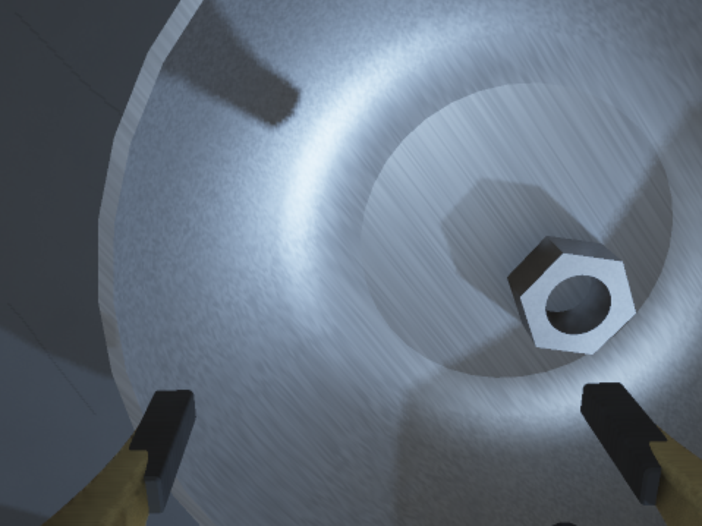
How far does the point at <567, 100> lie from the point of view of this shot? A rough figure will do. The depth is 0.16 metres.
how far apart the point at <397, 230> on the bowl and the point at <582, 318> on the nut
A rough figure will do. Around 0.05 metres.
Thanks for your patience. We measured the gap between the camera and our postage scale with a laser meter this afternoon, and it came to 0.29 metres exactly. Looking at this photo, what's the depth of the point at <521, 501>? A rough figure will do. 0.19 metres, roughly.
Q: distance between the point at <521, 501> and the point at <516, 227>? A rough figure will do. Straight line: 0.08 metres.
